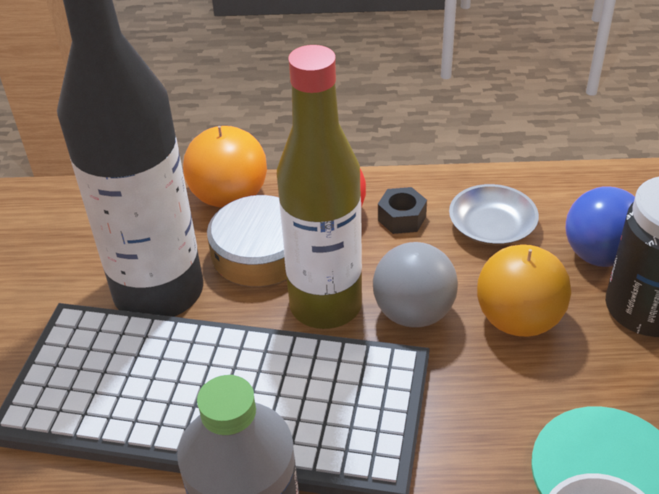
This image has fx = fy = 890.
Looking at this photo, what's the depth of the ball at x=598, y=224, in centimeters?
70.8 cm.
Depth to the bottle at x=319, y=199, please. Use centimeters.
61.7 cm.
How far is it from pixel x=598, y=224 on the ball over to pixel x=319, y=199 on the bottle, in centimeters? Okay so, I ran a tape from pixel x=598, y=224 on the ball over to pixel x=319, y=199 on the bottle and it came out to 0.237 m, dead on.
23.7 cm.
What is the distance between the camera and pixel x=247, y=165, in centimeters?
77.1 cm.
